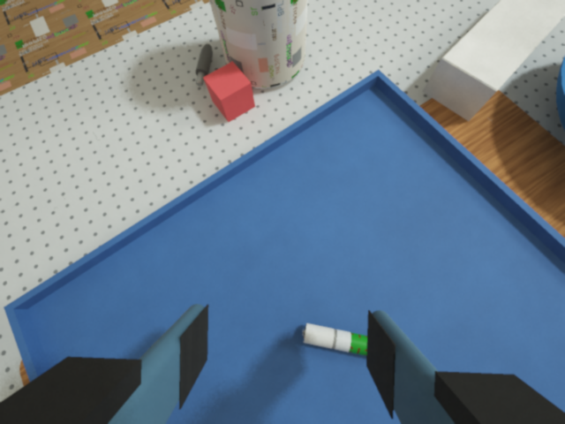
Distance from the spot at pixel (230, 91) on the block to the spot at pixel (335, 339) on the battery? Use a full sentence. A straight line from the spot at pixel (335, 339) on the battery to the spot at pixel (230, 91) on the block would be 17.5 cm long.
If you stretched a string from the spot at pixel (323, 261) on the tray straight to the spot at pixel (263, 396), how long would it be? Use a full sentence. The Euclidean distance from the spot at pixel (323, 261) on the tray to the spot at pixel (263, 396) measures 8.3 cm.
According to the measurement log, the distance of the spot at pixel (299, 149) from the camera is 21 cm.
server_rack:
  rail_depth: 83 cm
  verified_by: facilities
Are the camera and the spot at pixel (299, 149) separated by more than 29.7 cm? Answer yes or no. no
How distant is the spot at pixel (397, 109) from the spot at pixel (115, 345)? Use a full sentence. The vector from the spot at pixel (115, 345) to the spot at pixel (397, 109) has a length of 25.1 cm.
